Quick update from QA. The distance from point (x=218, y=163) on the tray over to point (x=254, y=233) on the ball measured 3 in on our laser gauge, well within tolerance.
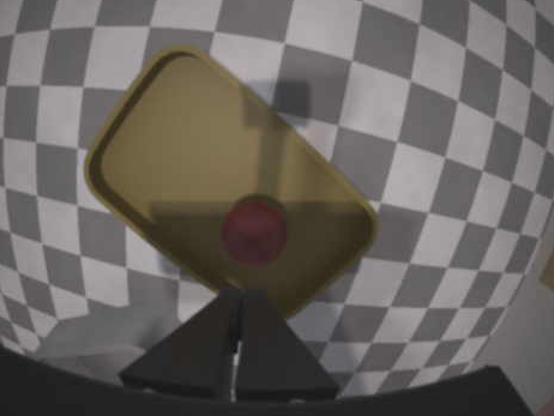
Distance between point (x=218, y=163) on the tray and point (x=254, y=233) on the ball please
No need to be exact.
3 in

